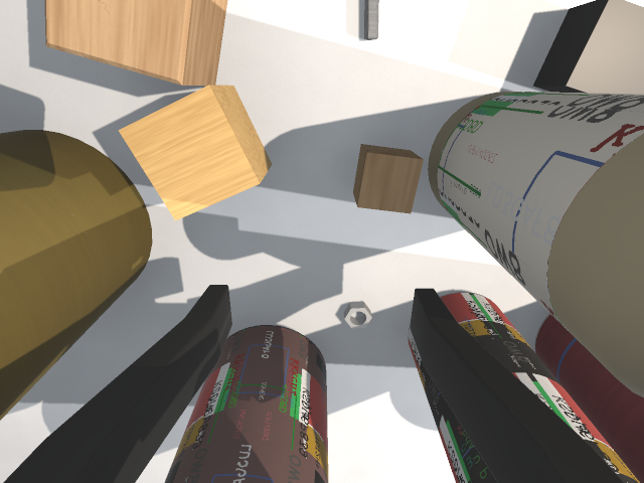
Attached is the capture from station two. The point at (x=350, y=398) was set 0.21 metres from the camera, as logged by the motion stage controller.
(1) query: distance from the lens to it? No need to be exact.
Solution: 0.21 metres.
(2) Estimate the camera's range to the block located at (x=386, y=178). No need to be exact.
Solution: About 0.14 metres.
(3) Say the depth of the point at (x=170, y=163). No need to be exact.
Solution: About 0.12 metres.
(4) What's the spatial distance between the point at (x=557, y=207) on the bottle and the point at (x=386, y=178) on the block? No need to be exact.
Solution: About 0.07 metres.
